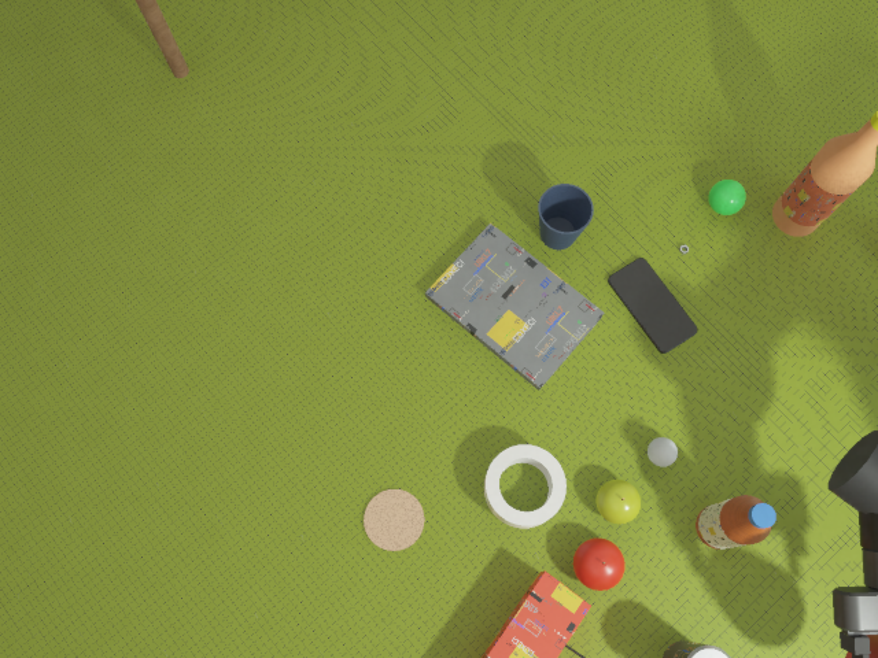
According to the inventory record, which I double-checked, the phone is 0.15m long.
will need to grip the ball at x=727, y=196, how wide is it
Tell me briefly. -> 0.06m
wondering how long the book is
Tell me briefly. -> 0.23m.
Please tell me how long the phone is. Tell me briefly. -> 0.15m.
